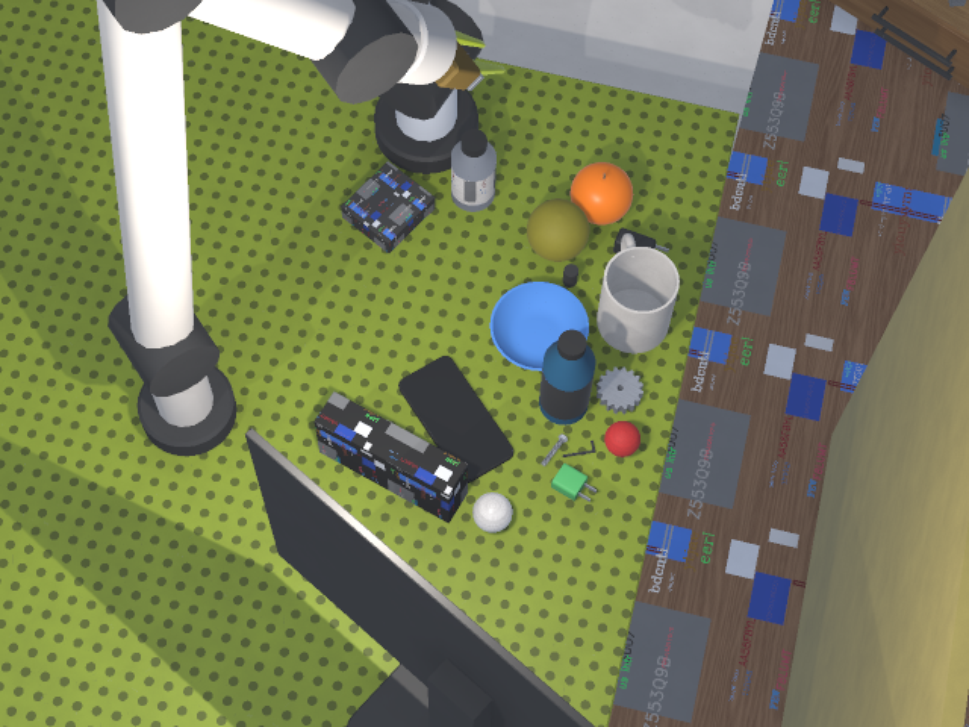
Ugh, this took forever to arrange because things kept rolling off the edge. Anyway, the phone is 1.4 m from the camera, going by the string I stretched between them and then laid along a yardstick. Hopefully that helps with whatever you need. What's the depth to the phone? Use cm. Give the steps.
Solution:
Depth = 140.0 cm, as given
So the depth is 140.0 cm.
